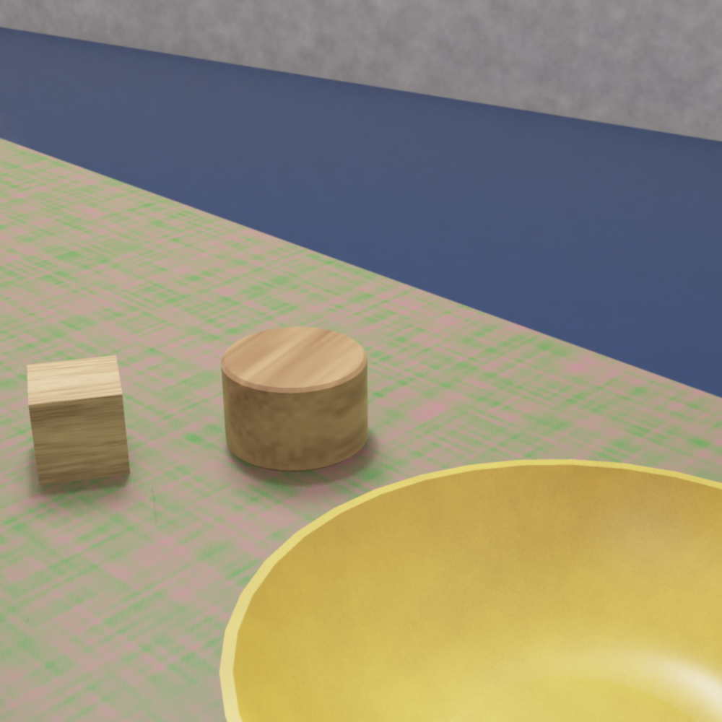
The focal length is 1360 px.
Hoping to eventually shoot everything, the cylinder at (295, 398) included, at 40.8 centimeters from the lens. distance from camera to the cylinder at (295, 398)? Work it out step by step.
True size ≈ 5.0 cm
Opposite edges: (223, 400), (366, 398)
Size in the image = √((366 − 223)² + (400 − 398)²) = 143 px
Depth = focal length × true size ÷ size in the image = 1360 × 5.0 ÷ 143 = 47.6 cm
